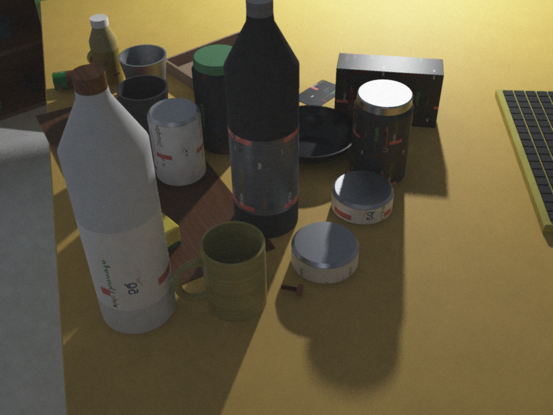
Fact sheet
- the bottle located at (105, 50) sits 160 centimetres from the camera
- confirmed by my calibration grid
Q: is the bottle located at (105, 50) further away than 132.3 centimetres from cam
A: Yes
